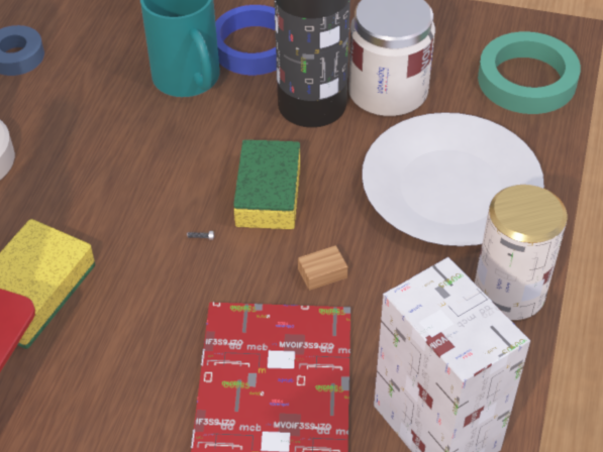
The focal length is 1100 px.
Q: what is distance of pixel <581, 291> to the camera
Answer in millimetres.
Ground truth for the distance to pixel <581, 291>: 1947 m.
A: Roughly 1947mm. The 1947 m figure must have the wrong number or unit.
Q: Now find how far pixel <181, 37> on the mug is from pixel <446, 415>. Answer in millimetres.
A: 523mm
